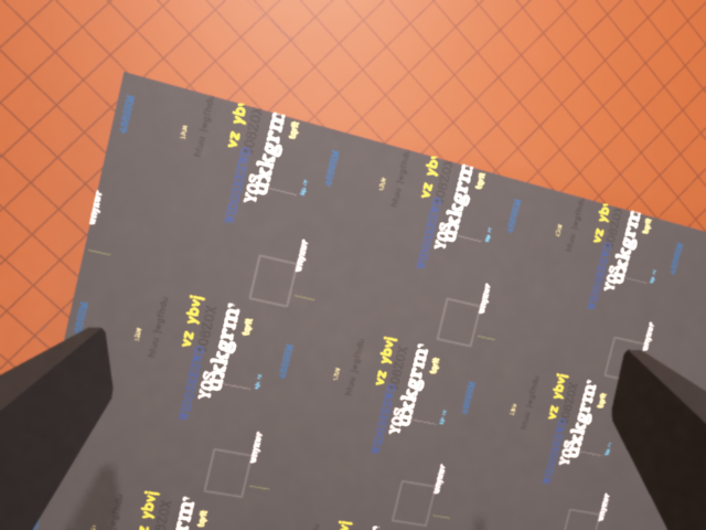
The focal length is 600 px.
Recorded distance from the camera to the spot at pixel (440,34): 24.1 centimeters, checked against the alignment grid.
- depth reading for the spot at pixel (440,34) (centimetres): 24.1
